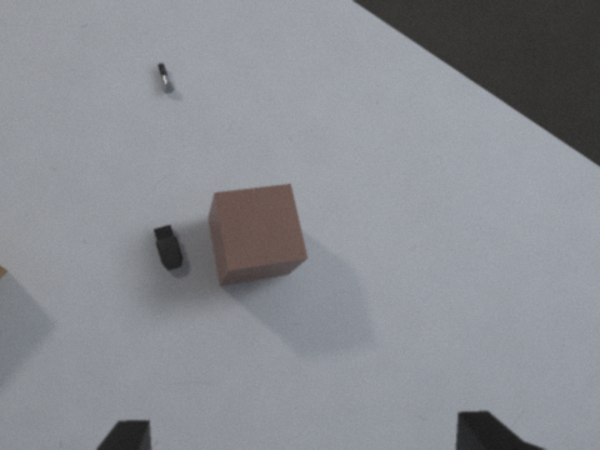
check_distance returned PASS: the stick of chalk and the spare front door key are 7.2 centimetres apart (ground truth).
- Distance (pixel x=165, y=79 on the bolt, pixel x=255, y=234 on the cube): 17.2 centimetres
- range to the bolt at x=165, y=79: 39.9 centimetres
